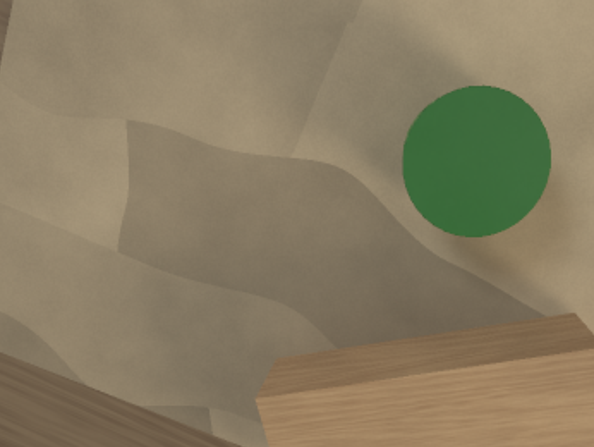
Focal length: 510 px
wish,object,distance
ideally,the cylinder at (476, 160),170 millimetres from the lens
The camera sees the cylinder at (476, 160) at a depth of 146 millimetres.
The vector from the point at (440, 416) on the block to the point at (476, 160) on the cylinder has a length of 87 millimetres.
